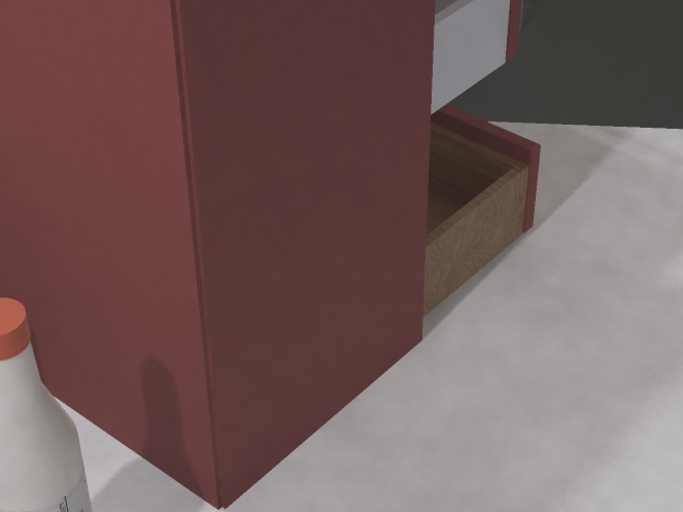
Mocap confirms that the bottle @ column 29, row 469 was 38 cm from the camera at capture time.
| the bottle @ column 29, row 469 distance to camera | 38 cm |
